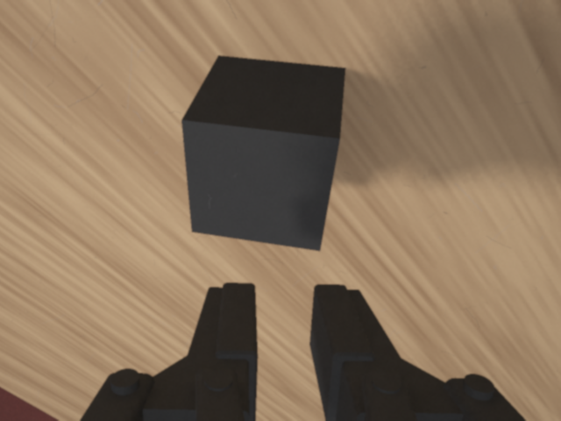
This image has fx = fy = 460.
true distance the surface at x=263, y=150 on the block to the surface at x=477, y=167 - 9 centimetres
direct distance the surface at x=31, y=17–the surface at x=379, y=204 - 15 centimetres
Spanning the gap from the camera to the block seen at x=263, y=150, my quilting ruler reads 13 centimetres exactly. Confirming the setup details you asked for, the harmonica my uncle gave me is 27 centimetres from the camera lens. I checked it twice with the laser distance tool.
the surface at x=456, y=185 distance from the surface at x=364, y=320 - 10.3 centimetres
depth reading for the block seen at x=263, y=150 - 13 centimetres
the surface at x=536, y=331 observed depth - 23.2 centimetres
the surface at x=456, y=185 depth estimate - 18.2 centimetres
